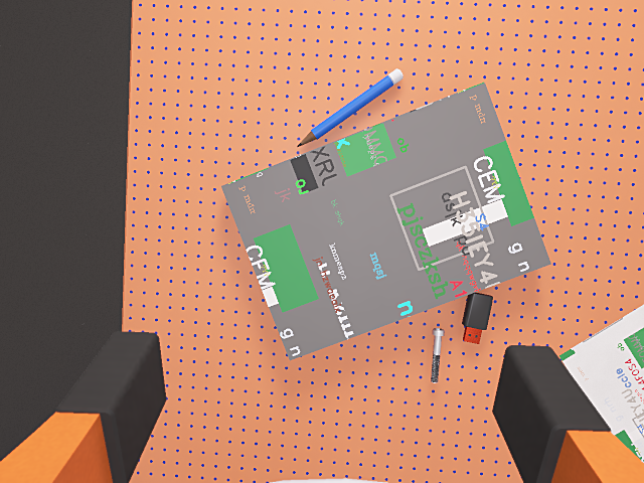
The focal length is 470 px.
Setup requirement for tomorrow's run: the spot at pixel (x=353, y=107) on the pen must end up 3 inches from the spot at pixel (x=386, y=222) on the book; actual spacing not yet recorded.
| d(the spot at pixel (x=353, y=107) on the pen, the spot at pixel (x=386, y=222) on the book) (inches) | 3.6 |
